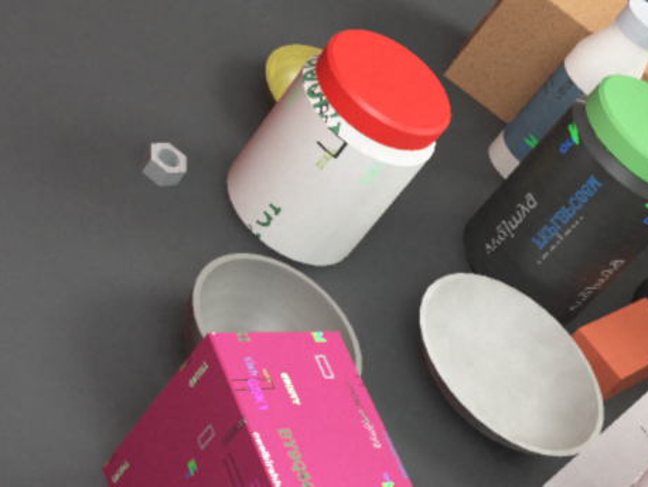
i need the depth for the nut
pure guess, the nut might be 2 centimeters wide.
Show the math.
Actual size ≈ 2.1 cm
Opposite edges: (143, 164), (184, 164)
Size in pixels = 184 − 143 = 41 px
Focal length ≈ 1480 px
Distance from the camera = focal length × actual size ÷ size in pixels = 1480 × 2.1 ÷ 41 = 75.8 cm
